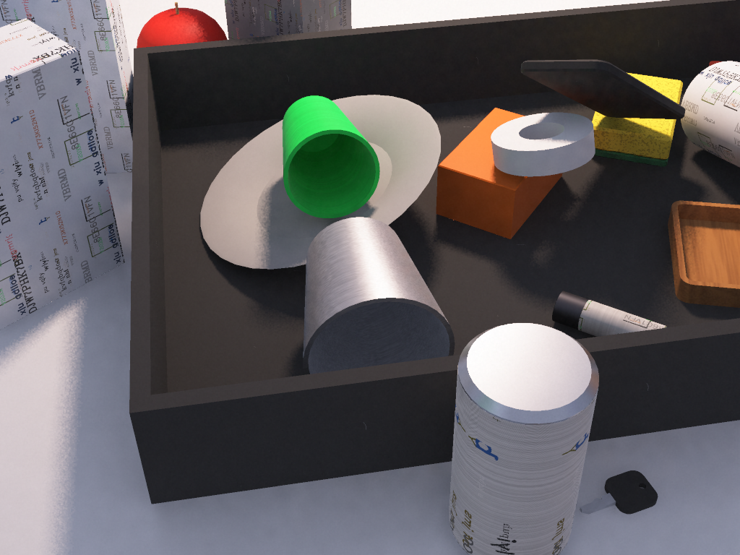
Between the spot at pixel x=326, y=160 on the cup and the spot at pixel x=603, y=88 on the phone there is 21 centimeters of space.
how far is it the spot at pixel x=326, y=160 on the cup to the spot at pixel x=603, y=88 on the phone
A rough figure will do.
21 centimeters.
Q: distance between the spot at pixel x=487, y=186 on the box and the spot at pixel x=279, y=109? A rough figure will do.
23 centimeters.
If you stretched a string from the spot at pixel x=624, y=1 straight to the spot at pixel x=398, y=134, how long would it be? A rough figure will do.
41 centimeters.
